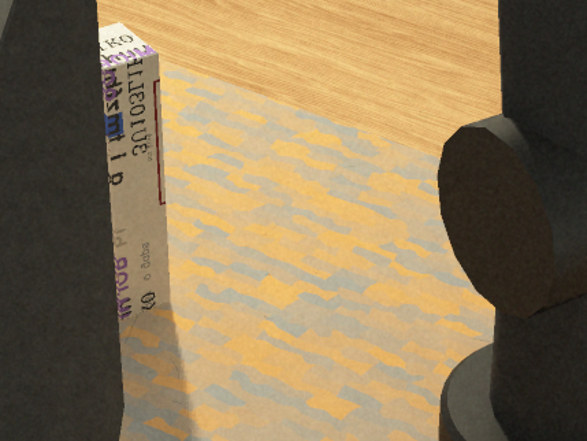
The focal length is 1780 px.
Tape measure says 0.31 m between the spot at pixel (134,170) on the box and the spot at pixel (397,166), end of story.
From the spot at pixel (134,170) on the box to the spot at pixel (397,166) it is 0.31 m.
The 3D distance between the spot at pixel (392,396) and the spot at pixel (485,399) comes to 0.09 m.
